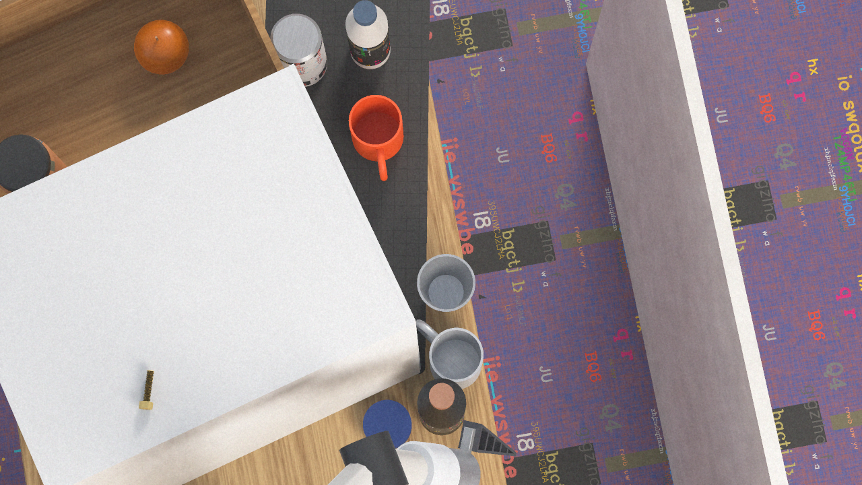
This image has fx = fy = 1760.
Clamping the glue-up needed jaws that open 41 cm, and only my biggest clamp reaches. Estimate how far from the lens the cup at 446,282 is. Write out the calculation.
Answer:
Physical span ~ 7.4 cm
Edge pixels: (417, 282), (475, 282)
Apparent span = 475 - 417 = 58 px
Depth = focal length * physical span / apparent span = 1760 * 7.4 / 58 = 224.6 cm
